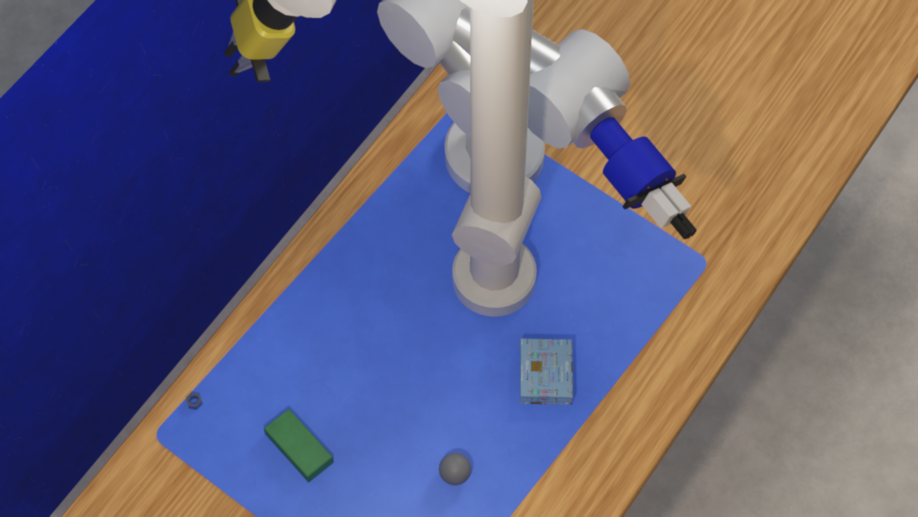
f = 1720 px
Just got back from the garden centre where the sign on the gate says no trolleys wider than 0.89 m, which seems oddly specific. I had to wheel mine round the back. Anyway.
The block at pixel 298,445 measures 0.05 m across.
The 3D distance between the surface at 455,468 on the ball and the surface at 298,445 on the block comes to 0.21 m.
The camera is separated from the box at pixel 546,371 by 2.31 m.
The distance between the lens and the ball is 2.23 m.
